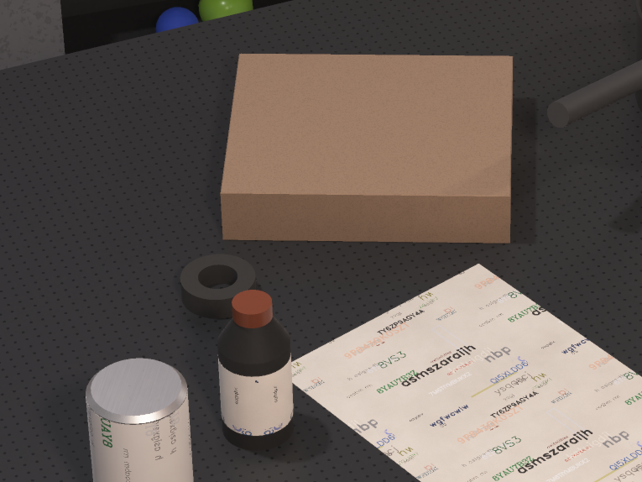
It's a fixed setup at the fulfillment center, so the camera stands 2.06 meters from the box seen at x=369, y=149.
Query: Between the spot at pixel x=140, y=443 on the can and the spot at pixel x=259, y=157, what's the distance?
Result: 0.31 meters
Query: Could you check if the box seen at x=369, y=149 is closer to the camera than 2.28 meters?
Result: yep
